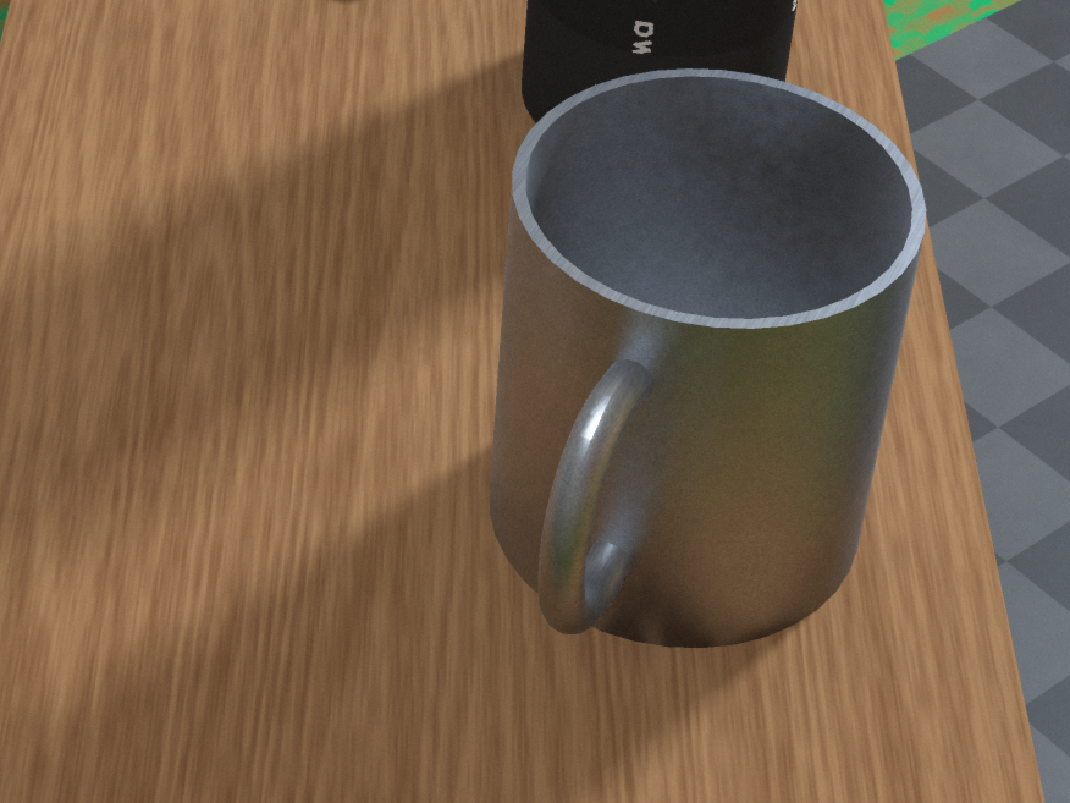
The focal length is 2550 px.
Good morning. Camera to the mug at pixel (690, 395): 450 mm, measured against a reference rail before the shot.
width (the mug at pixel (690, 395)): 74 mm.
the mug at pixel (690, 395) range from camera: 450 mm.
